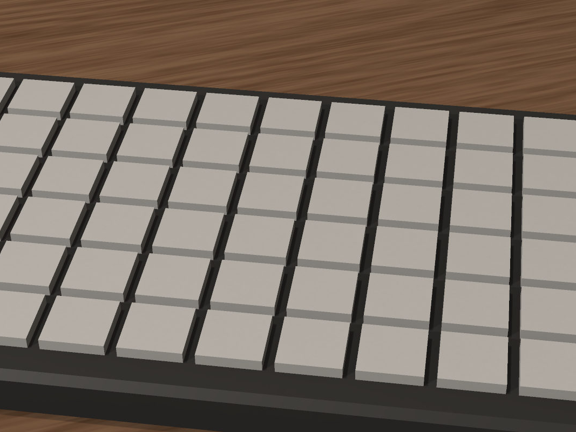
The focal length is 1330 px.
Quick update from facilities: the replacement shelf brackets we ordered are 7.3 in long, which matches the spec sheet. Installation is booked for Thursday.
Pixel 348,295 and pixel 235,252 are 1.3 in apart.
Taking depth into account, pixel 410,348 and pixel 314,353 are 0.9 in apart.
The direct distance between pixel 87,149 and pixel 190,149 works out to 1.1 in.
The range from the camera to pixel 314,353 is 12.3 in.
